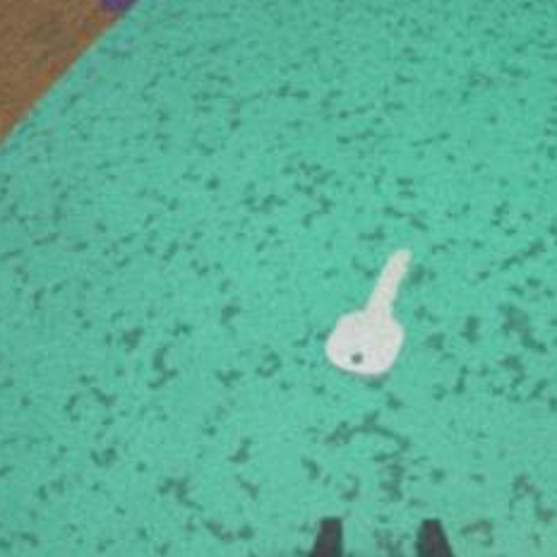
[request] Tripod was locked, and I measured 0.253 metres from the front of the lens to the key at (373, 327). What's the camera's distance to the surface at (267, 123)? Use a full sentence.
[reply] The camera sees the surface at (267, 123) at a depth of 0.354 metres.
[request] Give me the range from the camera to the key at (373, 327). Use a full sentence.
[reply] The key at (373, 327) sits 0.253 metres from the camera.
